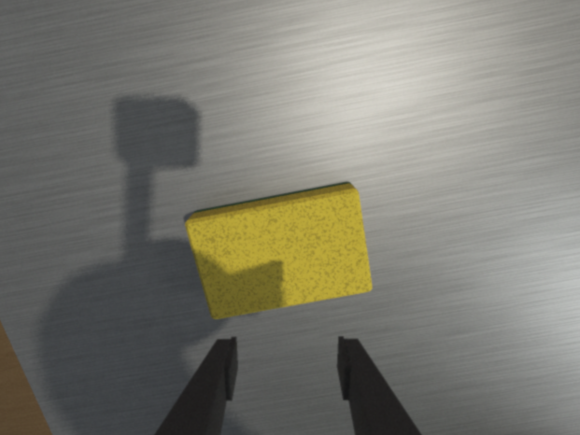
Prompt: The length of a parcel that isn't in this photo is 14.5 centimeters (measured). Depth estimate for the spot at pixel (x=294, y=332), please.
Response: 28.5 centimeters

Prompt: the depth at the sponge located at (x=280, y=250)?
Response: 23.9 centimeters

